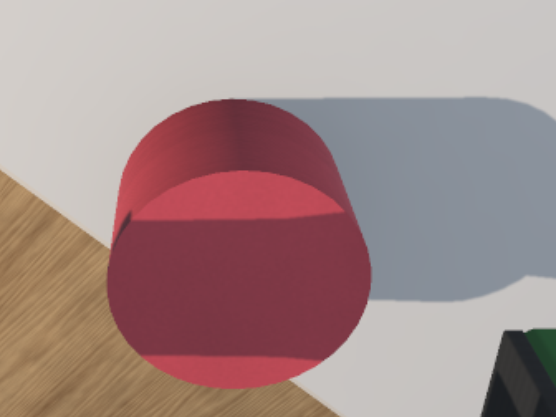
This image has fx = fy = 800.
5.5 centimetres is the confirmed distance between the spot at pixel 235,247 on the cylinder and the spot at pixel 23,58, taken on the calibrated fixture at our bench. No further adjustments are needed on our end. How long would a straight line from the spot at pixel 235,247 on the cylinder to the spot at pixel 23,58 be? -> 5.5 centimetres
